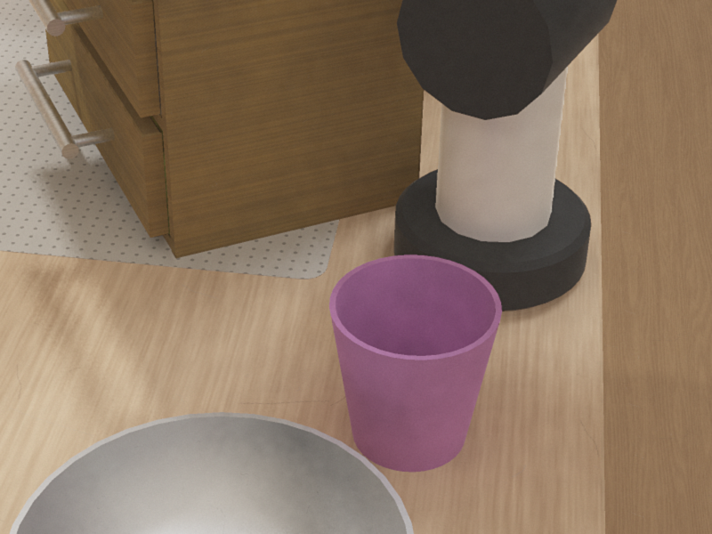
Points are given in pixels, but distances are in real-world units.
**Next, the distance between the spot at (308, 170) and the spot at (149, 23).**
143 millimeters

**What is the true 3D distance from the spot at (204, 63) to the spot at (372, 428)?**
236 millimeters

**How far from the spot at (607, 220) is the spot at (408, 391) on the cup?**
1418 millimeters

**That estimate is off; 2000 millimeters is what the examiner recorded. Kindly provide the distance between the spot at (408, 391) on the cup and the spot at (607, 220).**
2000 millimeters

